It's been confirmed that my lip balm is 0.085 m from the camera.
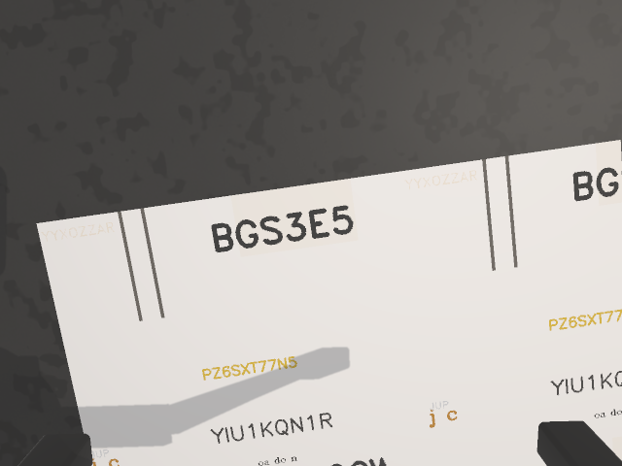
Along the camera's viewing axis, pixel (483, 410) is 0.207 m out.
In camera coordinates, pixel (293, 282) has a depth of 0.198 m.
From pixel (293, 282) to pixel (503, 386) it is 0.09 m.
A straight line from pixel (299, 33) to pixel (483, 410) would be 0.155 m long.
